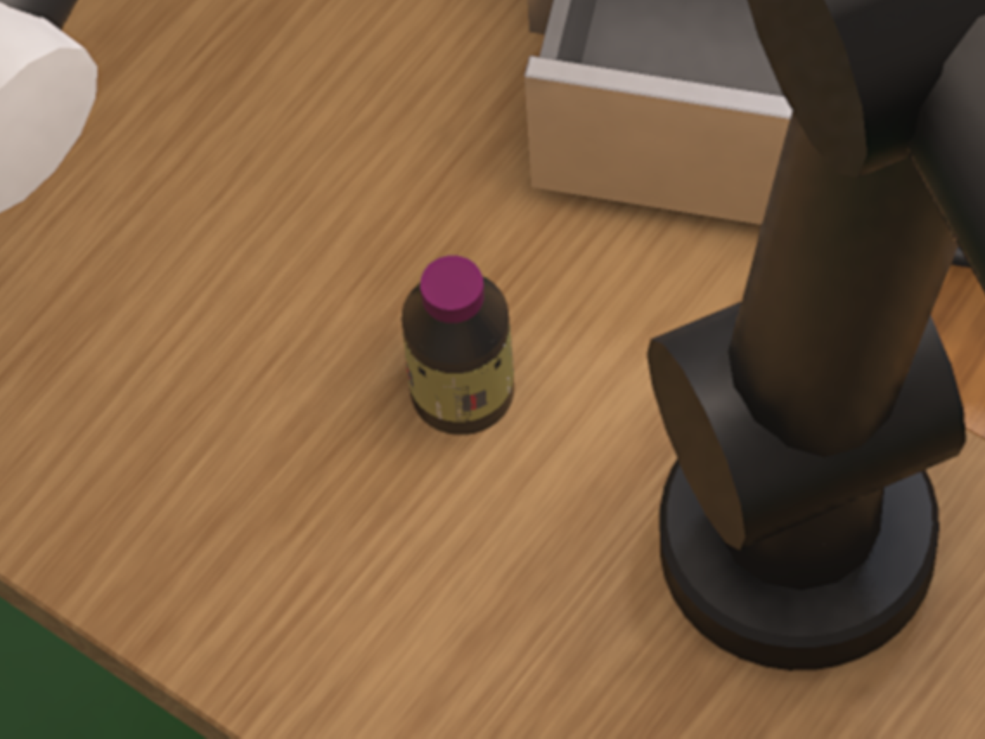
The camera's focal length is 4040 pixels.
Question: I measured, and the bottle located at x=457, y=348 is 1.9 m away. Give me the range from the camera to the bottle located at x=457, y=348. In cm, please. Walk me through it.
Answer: Distance ≈ 190.0 cm (given)
Answer: 190.0 cm
